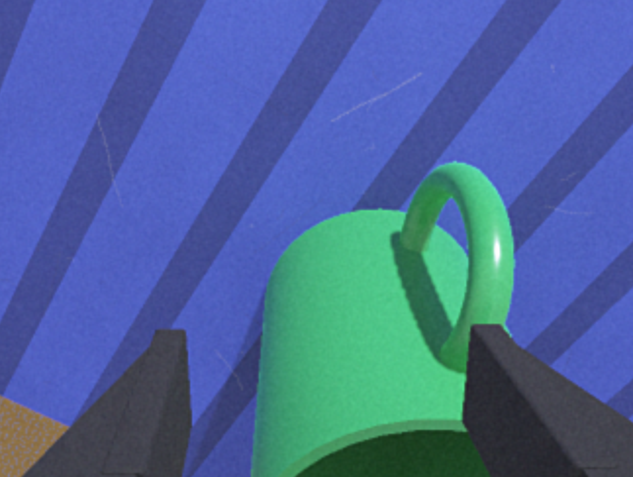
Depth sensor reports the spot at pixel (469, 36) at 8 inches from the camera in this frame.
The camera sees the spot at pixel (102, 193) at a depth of 9 inches.
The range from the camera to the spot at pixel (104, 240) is 9 inches.
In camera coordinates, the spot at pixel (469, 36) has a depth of 8 inches.
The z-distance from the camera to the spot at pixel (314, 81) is 8 inches.
